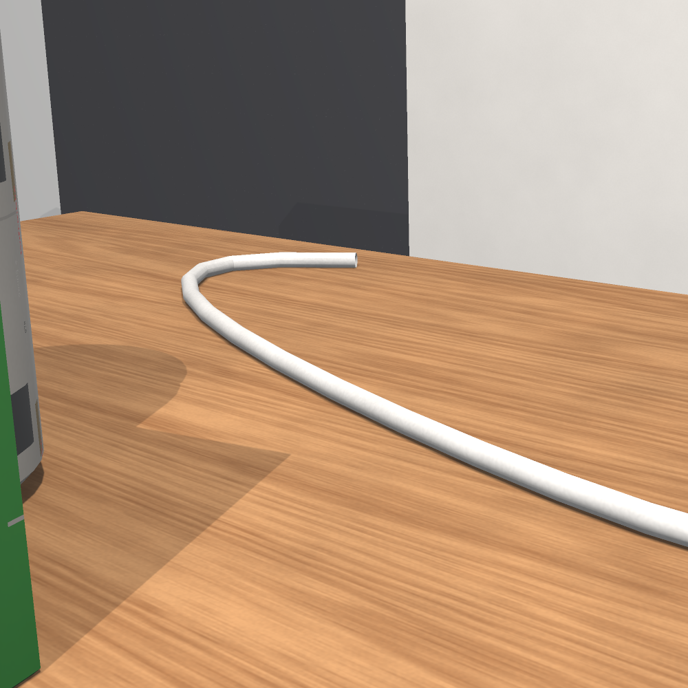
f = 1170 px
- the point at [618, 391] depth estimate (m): 0.28
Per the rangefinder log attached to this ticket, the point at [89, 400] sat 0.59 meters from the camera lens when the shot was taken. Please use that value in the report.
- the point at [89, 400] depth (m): 0.59
